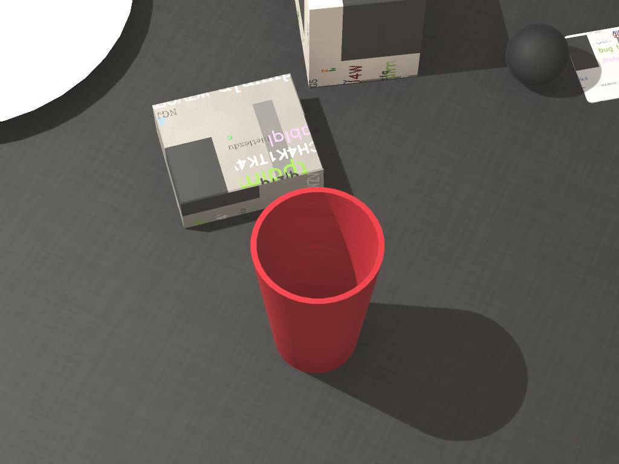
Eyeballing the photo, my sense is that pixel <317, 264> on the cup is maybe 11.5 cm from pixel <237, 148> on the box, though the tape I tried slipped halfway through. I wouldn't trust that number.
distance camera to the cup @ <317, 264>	75.5 cm
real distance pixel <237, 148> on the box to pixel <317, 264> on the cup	9.7 cm
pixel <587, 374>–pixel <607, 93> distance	19.6 cm
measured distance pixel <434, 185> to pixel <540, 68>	9.7 cm
